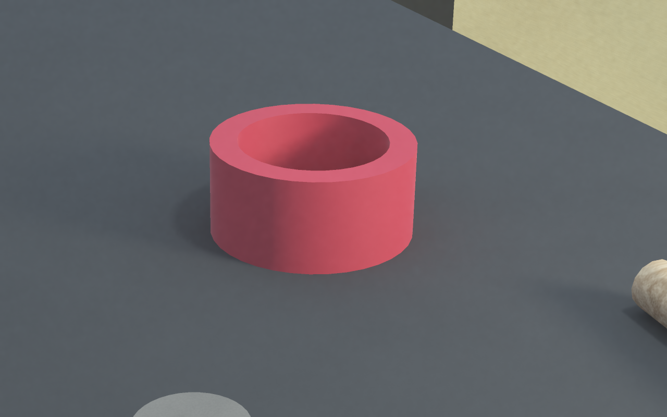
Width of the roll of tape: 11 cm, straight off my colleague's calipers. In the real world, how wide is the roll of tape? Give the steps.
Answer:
True size ≈ 11.0 cm (from the question)
No estimate is needed, so the answer is 11.0 cm.
